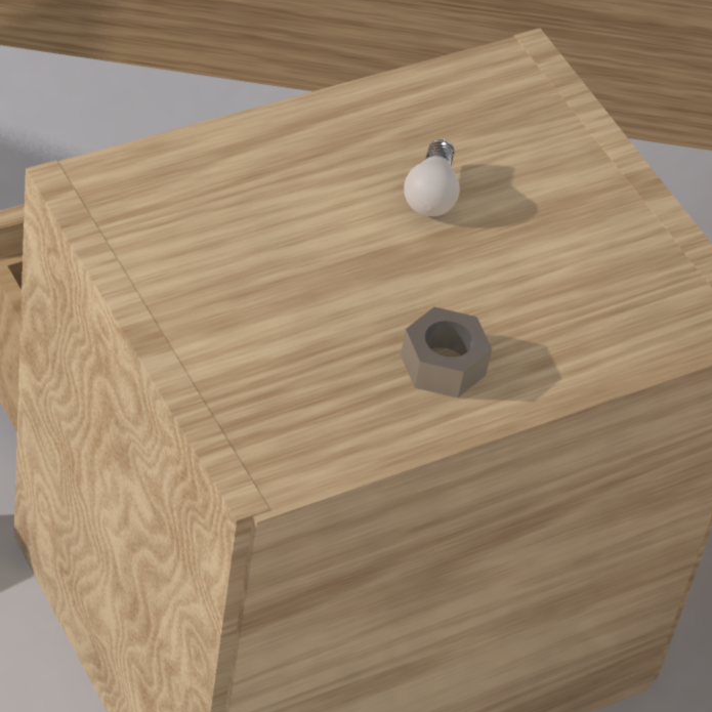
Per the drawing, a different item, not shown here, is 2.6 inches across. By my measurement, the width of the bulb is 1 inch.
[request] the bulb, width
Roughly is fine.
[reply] 1 inch
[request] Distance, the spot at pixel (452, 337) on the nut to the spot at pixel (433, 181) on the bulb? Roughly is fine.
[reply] 4 inches
